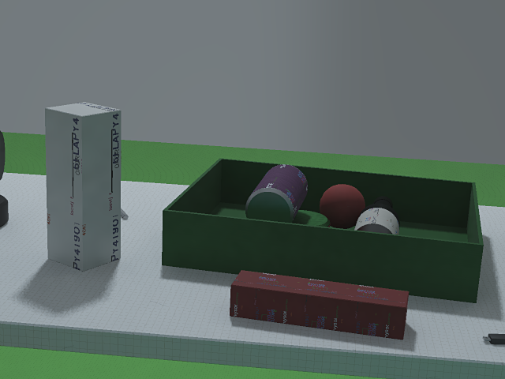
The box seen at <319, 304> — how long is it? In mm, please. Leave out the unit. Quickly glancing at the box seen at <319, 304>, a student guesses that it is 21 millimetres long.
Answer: 196
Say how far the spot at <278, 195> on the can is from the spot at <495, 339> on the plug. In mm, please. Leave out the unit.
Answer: 337
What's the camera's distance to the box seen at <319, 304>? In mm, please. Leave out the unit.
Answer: 963
